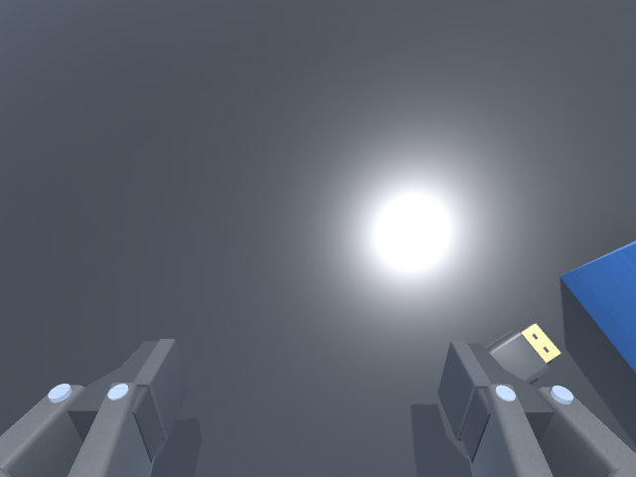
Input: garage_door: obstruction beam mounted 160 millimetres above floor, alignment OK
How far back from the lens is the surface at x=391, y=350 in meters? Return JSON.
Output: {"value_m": 0.147}
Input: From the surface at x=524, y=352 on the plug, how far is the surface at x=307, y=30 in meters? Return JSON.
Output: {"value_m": 0.249}
